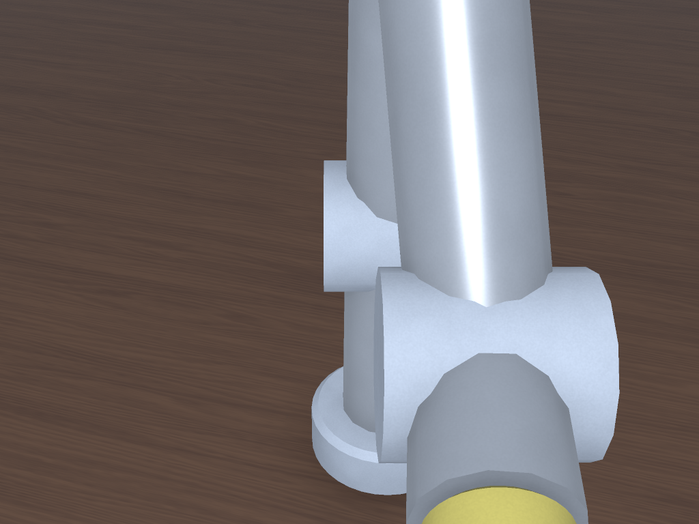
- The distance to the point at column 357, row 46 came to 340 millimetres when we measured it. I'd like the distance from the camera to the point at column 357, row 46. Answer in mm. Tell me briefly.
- Measured from the camera, the point at column 357, row 46 is 340 millimetres away.
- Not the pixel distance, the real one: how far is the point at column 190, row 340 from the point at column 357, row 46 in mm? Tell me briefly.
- The point at column 190, row 340 and the point at column 357, row 46 are 281 millimetres apart.
